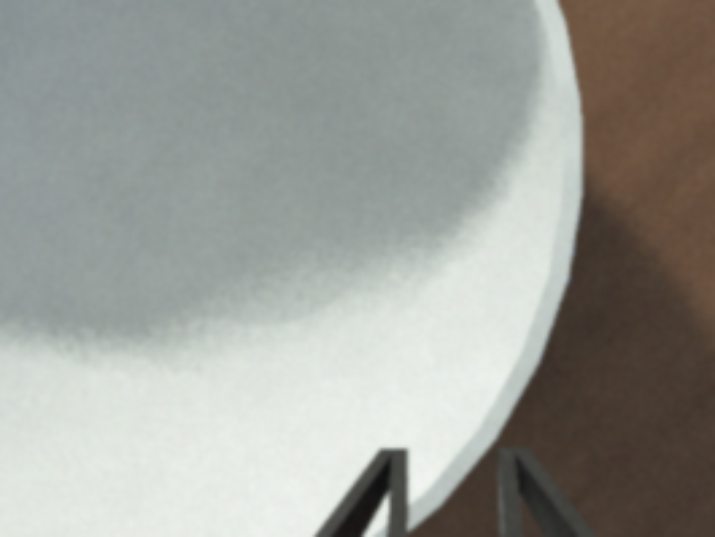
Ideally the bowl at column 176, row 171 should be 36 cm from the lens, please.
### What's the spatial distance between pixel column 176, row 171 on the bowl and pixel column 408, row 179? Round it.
about 5 cm

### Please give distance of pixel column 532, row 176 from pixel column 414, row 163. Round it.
about 4 cm

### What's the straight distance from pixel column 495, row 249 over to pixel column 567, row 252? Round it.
about 4 cm

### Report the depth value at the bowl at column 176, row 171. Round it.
about 26 cm

